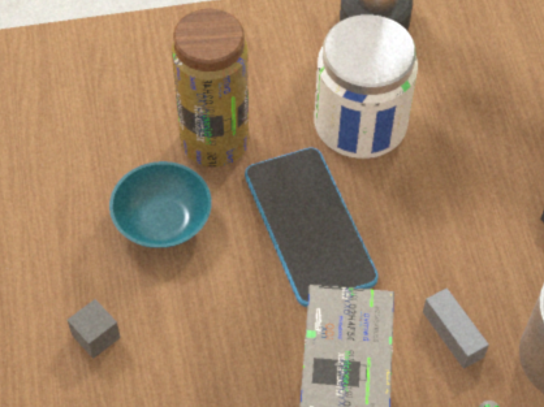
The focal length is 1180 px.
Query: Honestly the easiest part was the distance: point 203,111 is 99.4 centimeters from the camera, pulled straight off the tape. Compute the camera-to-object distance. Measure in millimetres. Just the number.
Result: 994
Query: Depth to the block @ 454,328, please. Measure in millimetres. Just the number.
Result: 956
